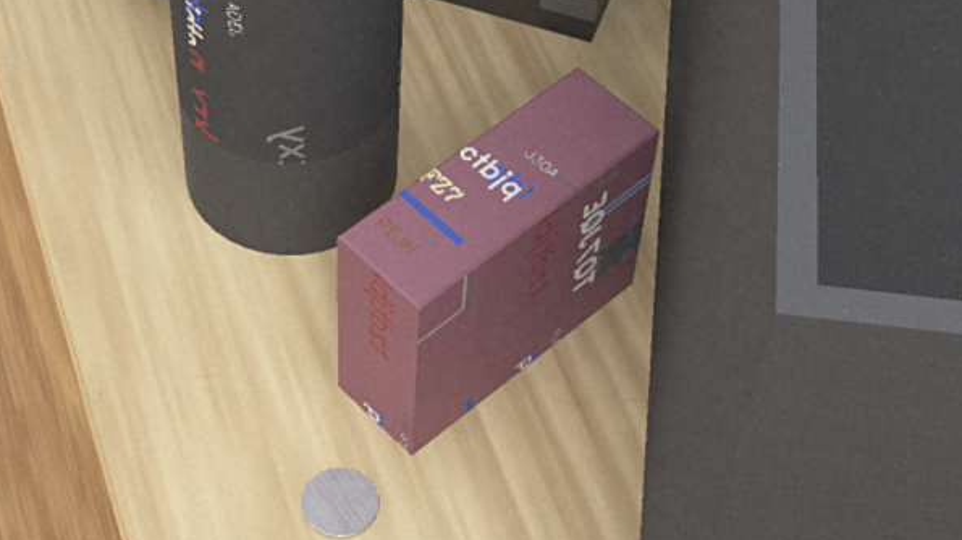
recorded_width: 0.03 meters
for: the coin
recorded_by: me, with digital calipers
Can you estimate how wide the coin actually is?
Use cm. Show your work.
Actual size = 3.0 cm, as given
Answer: 3.0 cm
